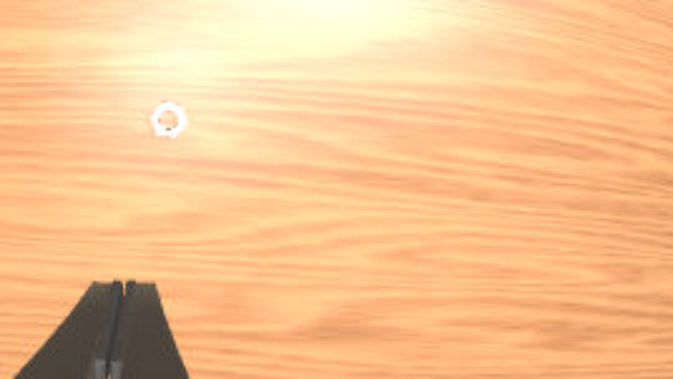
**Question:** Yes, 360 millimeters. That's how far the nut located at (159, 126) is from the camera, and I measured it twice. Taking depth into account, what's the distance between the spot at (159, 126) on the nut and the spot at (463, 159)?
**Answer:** 205 millimeters.

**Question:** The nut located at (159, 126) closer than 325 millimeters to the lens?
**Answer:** No.

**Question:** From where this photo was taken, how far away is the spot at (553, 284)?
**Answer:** 469 millimeters.

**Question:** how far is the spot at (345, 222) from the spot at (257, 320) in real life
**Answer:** 89 millimeters.

